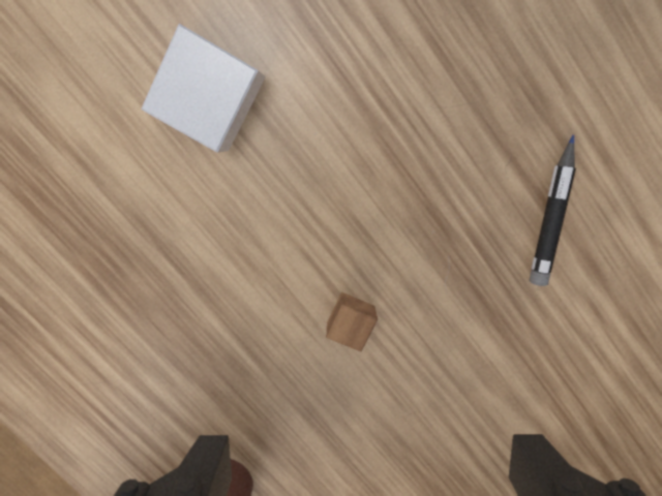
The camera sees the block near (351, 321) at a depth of 25 cm.
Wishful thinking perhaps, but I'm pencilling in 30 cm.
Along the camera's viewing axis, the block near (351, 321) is 25 cm out.
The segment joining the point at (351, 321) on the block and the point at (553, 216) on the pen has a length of 13 cm.
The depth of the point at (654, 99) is 24 cm.
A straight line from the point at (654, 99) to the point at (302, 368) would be 25 cm long.
